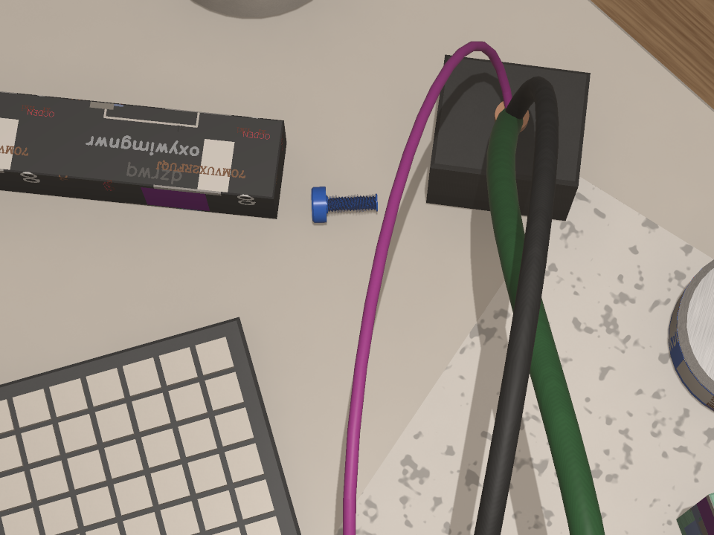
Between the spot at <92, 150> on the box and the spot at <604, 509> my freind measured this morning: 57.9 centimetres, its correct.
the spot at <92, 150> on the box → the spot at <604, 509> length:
57.9 centimetres.
